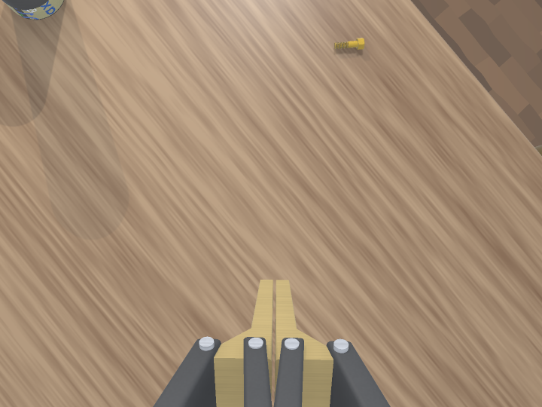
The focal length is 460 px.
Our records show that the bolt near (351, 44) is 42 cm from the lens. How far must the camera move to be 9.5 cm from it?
32.5 cm.
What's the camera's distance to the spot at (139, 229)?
40.7 cm.
